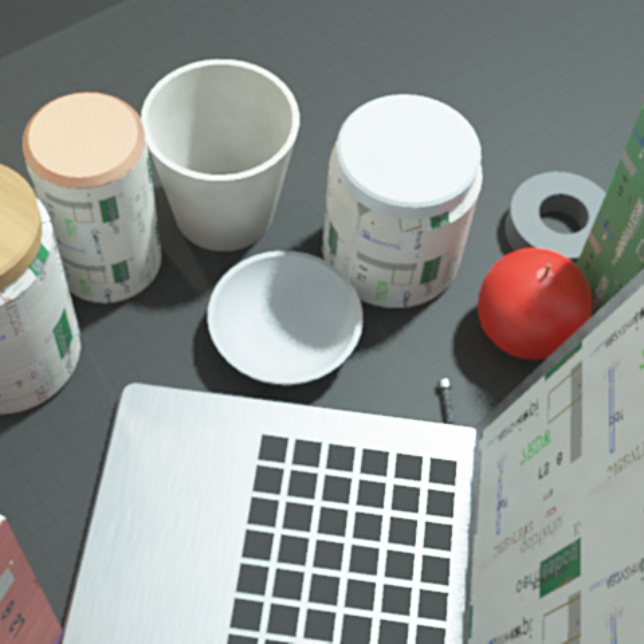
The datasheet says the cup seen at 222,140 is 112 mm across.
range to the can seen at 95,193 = 801 mm
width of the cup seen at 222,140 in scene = 112 mm
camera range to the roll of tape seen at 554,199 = 970 mm
